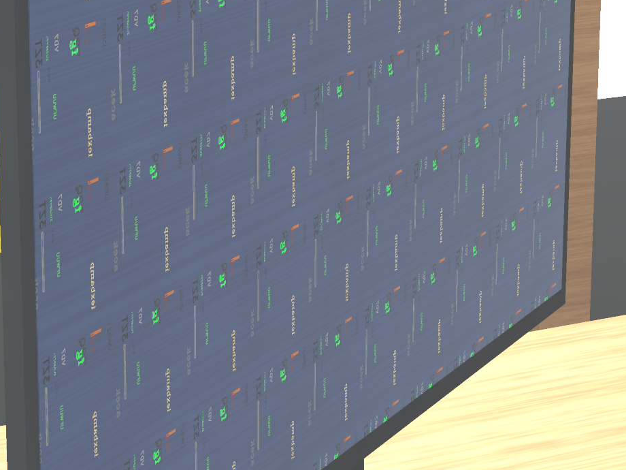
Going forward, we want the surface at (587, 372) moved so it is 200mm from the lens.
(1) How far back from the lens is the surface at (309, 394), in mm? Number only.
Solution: 1075
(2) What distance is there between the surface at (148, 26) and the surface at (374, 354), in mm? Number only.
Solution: 287
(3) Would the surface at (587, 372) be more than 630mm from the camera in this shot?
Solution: yes
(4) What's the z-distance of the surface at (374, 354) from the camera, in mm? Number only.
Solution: 1139
